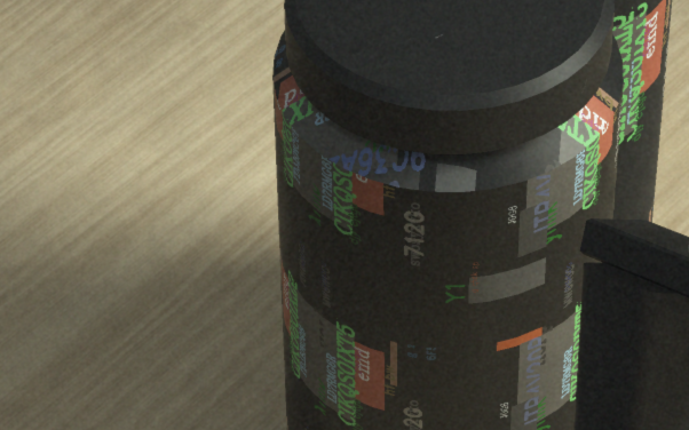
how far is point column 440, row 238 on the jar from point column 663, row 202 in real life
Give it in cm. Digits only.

18.6

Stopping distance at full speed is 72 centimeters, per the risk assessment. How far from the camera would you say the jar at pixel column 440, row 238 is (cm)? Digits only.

54.9

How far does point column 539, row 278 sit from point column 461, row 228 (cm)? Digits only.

2.5

